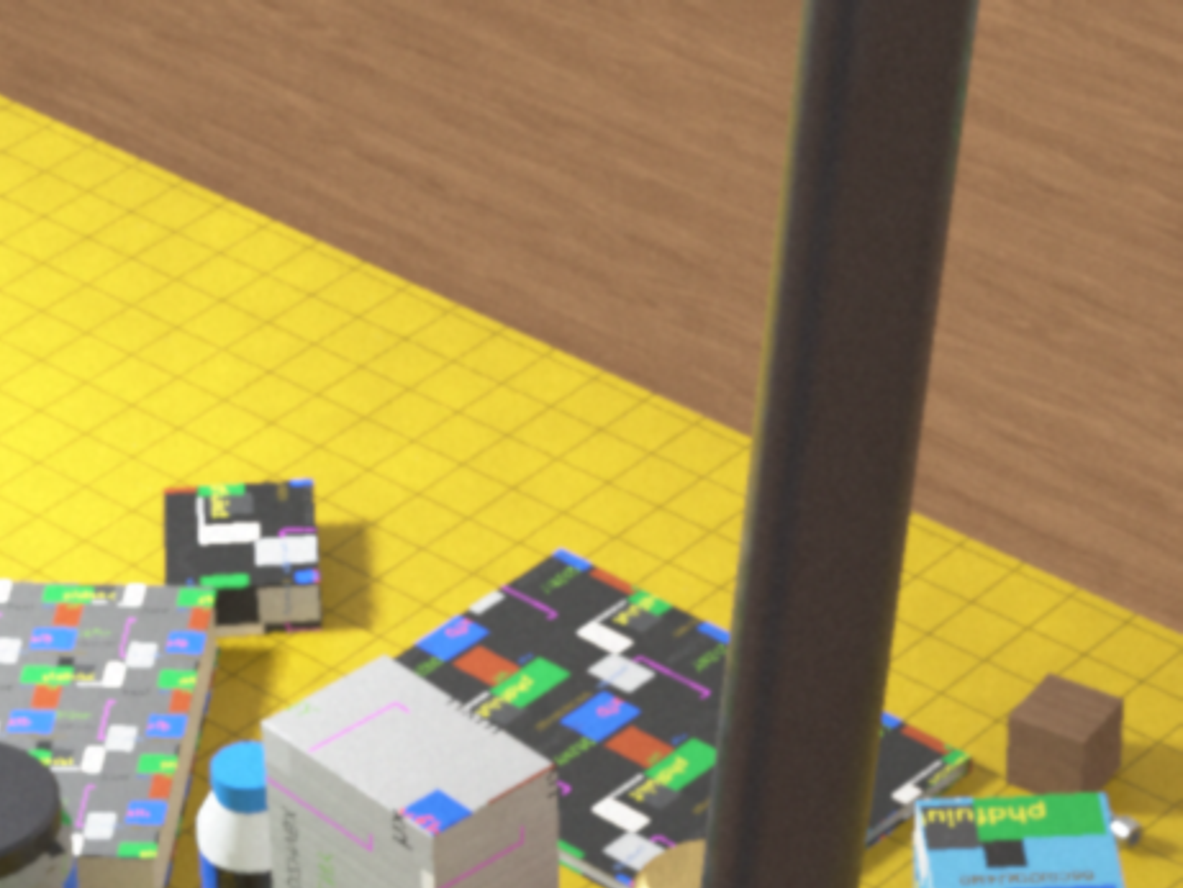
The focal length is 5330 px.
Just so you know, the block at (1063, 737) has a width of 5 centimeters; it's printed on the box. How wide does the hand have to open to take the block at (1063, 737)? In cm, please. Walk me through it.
Physical size = 5.0 cm (given)
There's nothing to calculate: the width is 5.0 cm.
